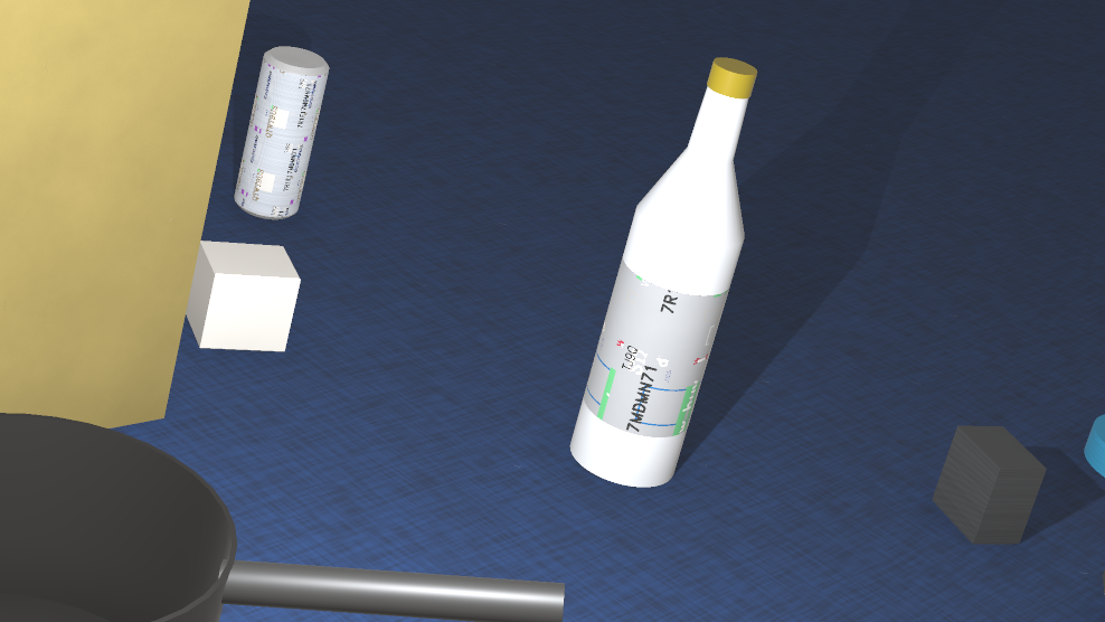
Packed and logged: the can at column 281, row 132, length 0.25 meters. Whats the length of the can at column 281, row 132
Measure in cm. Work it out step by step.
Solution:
Real size = 25.0 cm (your figure)
No estimate is needed, so the answer is 25.0 cm.
